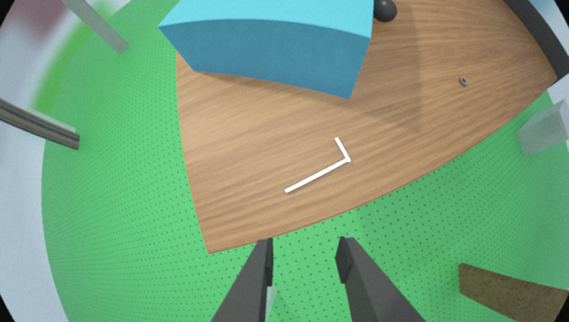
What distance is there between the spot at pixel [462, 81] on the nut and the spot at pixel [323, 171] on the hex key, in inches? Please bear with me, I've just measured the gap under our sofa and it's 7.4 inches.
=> roughly 9.9 inches
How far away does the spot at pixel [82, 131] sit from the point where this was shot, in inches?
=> roughly 56.4 inches
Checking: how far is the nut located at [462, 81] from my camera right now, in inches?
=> roughly 7.1 inches
